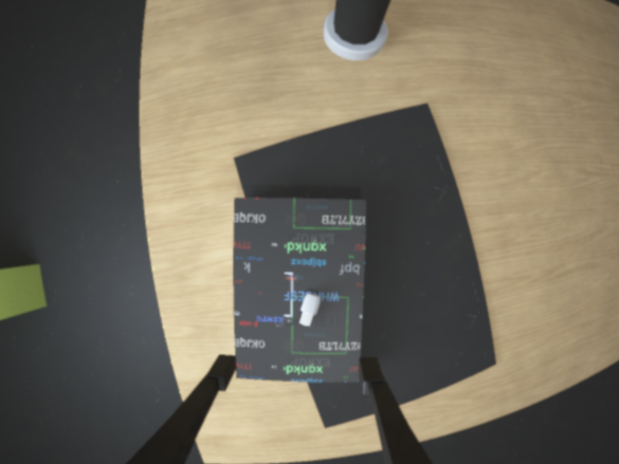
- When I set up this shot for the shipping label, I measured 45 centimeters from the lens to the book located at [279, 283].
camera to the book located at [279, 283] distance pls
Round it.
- 45 centimeters.
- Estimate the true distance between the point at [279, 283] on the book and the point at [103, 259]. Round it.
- Around 132 centimeters.
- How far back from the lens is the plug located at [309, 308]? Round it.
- Around 43 centimeters.
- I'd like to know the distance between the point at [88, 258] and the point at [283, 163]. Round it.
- Around 139 centimeters.
